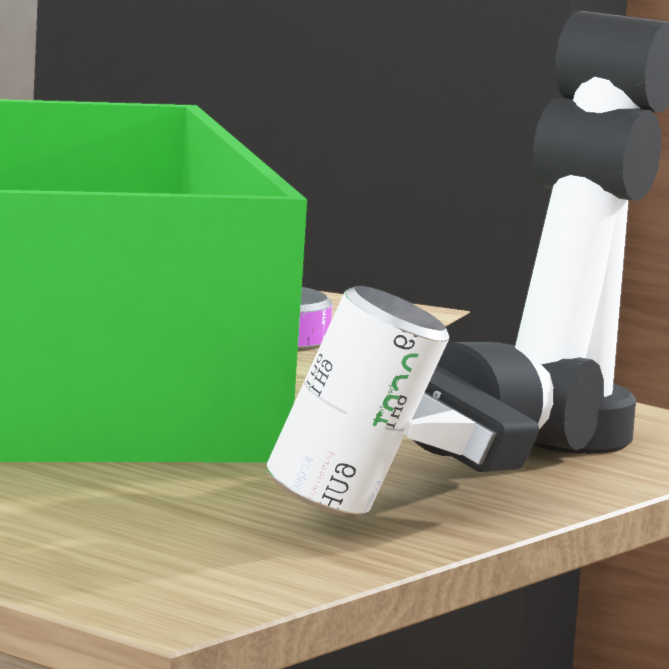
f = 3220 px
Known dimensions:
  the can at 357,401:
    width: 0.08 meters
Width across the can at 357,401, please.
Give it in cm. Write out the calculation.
True size: about 8.0 cm (from the question)
So the width is 8.0 cm.
